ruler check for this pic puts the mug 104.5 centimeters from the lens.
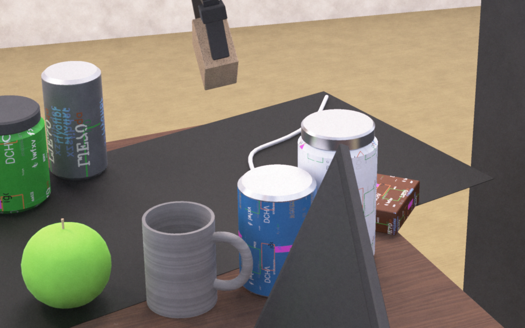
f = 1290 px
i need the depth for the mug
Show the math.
Depth ≈ 104.5 cm (your figure)
No estimate is needed, so the answer is 104.5 cm.
